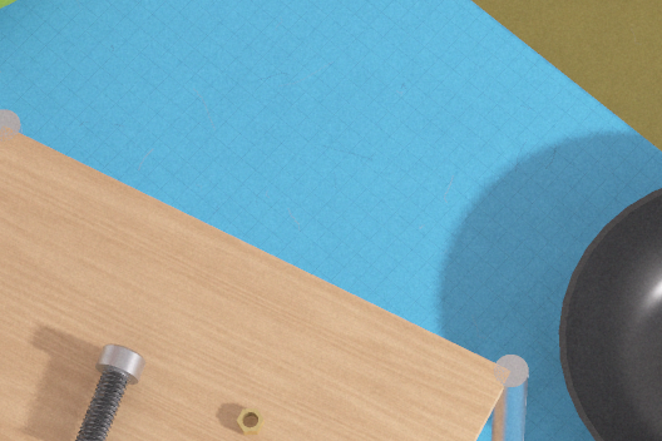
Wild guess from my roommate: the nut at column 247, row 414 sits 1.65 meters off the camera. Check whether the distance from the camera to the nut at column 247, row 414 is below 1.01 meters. no
